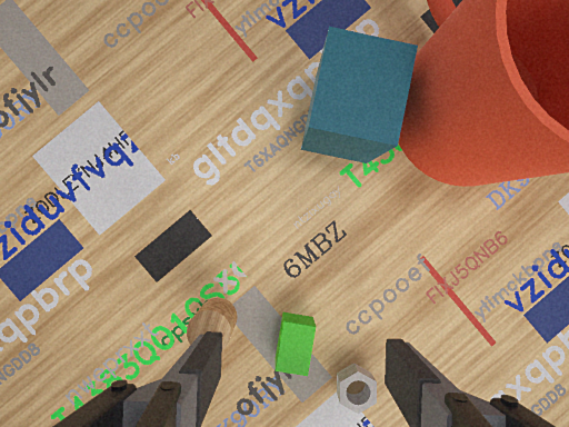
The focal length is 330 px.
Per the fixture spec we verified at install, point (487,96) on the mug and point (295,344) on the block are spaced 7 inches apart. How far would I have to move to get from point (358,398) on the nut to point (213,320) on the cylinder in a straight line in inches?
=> 4.7 inches.
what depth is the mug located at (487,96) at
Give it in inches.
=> 5.6 inches.
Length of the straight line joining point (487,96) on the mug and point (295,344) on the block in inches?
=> 7 inches.
